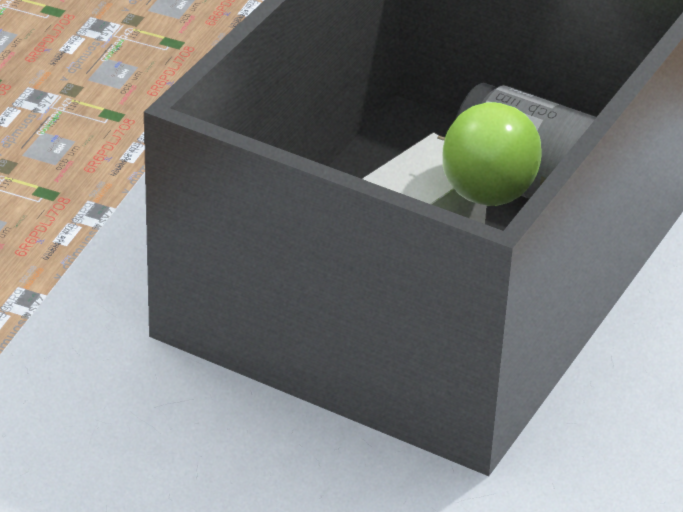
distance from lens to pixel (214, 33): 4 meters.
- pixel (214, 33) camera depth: 4 meters
